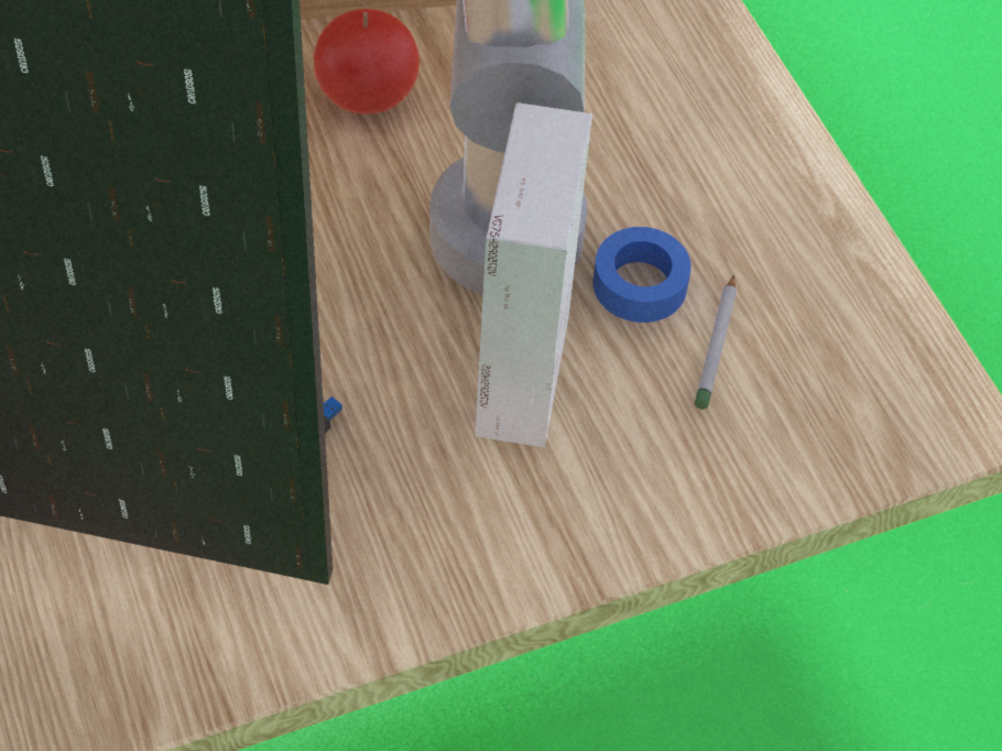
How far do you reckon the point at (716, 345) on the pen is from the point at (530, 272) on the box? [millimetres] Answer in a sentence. It's about 187 millimetres.
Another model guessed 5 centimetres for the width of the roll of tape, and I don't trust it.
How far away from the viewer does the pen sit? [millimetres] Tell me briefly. 1037 millimetres from the camera.
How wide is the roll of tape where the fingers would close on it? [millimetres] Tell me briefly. Somewhere near 52 millimetres.
